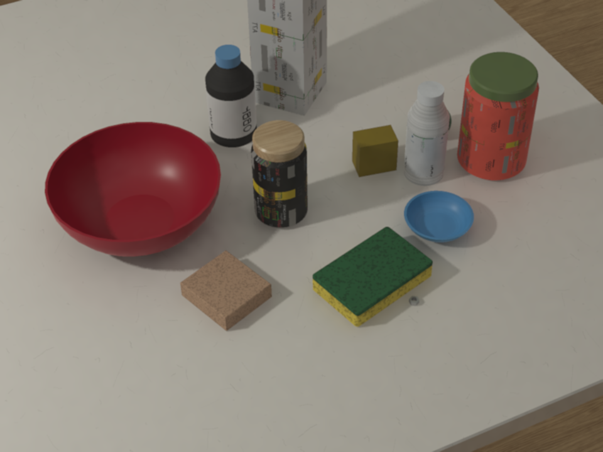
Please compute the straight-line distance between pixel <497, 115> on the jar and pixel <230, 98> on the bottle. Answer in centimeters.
31.6
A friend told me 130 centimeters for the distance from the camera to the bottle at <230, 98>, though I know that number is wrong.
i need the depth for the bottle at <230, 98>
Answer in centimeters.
133.9
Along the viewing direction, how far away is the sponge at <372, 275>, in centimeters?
120.8
